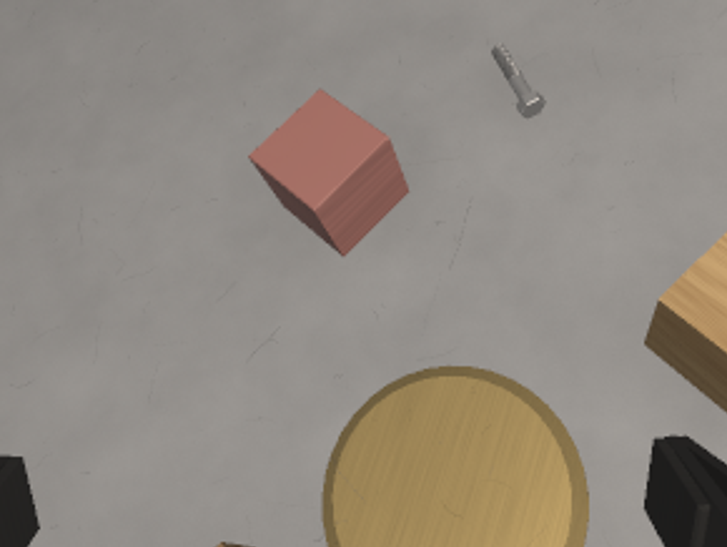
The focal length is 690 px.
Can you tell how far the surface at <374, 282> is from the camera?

Roughly 0.332 m.

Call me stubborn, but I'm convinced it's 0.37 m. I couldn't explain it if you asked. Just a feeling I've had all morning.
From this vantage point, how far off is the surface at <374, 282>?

I'd say 0.332 m.

